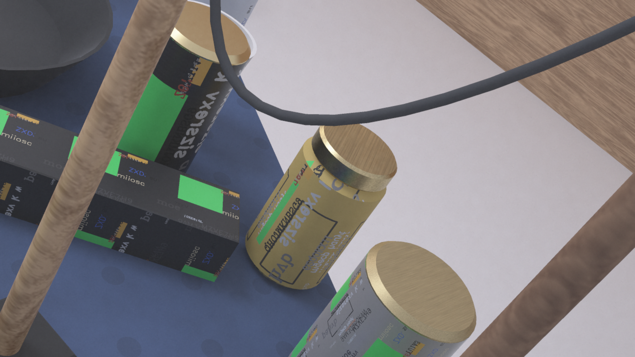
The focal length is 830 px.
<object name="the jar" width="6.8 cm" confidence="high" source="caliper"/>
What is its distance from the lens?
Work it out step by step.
True span ≈ 6.8 cm, as given
Endpoints: (281, 179), (358, 230)
Span in the image = sqrt((358 - 281)^2 + (230 - 179)^2) = 92 px
Distance from the camera = focal length * true span / span in the image = 830 * 6.8 / 92 = 61.3 cm
